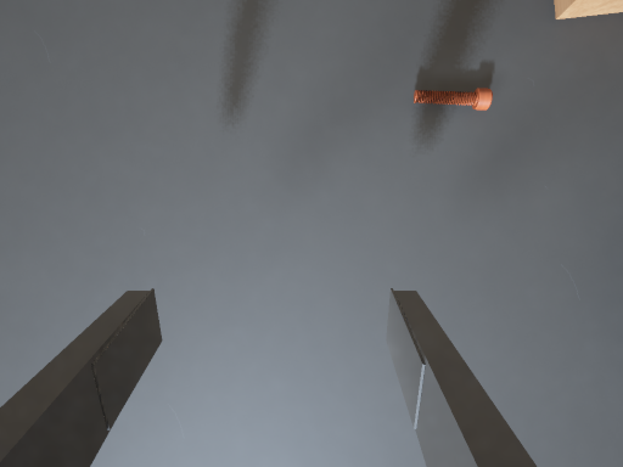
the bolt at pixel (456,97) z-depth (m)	0.142
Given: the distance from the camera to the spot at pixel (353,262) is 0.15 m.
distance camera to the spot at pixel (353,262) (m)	0.15
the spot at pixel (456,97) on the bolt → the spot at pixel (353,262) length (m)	0.074
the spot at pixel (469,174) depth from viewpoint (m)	0.147
